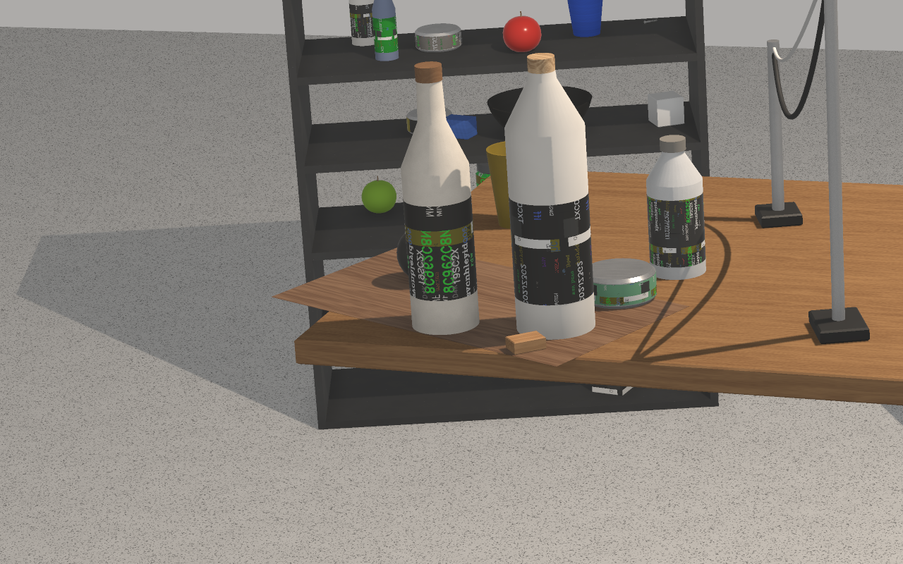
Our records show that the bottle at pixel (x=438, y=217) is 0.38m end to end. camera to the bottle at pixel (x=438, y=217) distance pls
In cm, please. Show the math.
Real span = 38.0 cm (as stated)
Endpoints: (427, 61), (446, 334)
Apparent span = sqrt((446 - 427)**2 + (334 - 61)**2) = 274 px
Focal length ~ 3010 px
Depth = focal length * real span / apparent span = 3010 * 38.0 / 274 = 417.4 cm
